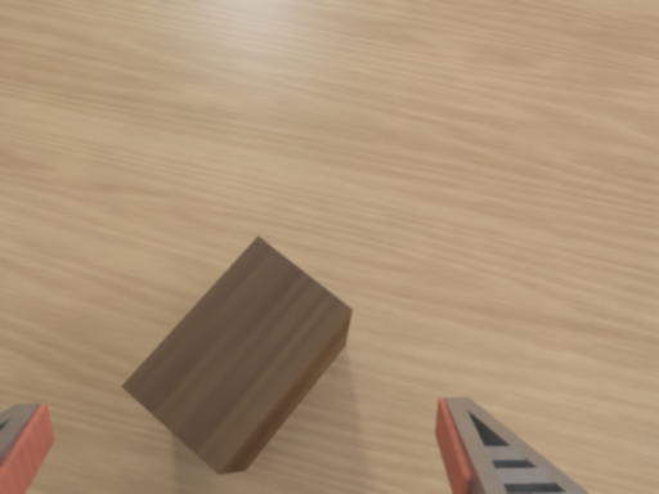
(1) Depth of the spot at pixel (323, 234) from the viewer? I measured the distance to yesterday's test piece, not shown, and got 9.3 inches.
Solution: approximately 5.7 inches
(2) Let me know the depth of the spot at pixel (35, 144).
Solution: approximately 6 inches
